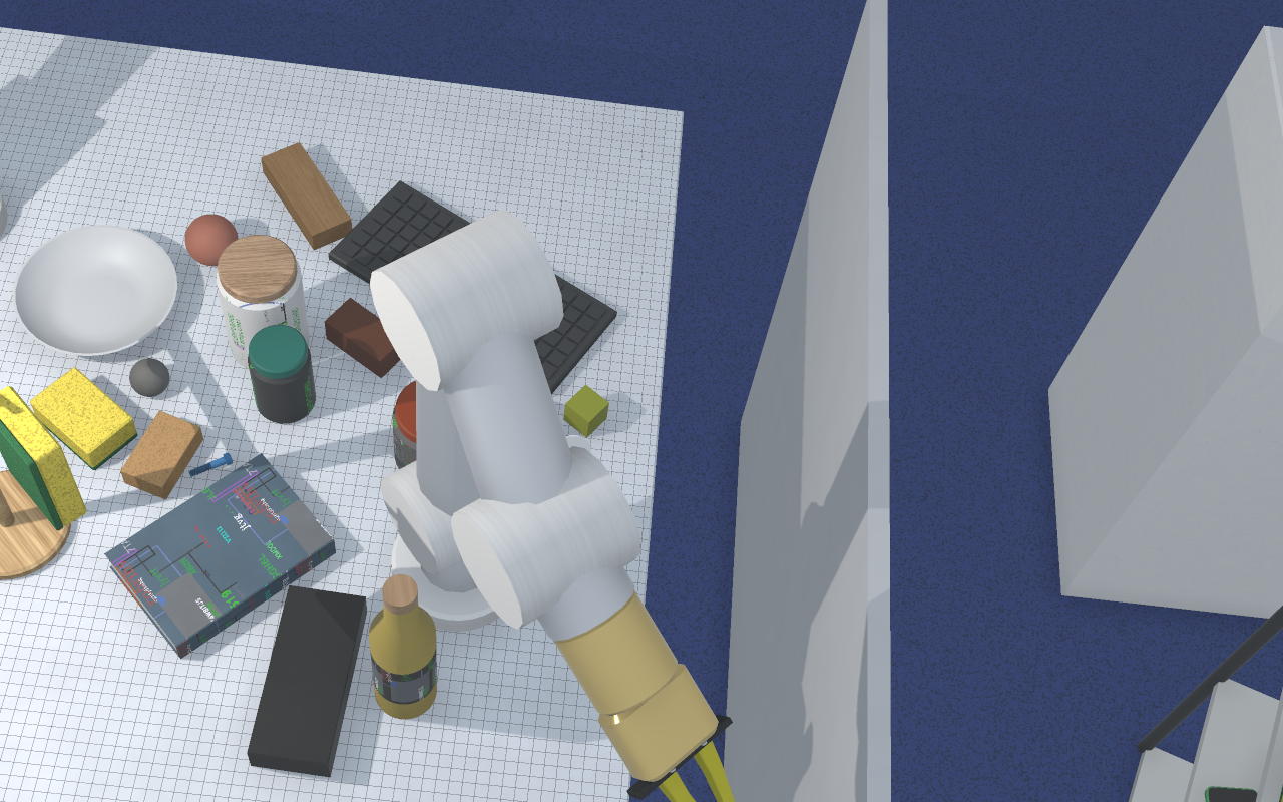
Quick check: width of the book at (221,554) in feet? Measured across, the book at (221,554) comes to 0.6 ft.
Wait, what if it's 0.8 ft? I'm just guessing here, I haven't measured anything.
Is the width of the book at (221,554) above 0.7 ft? nope
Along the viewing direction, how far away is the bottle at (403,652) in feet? Measured from the camera, the bottle at (403,652) is 4.8 ft away.
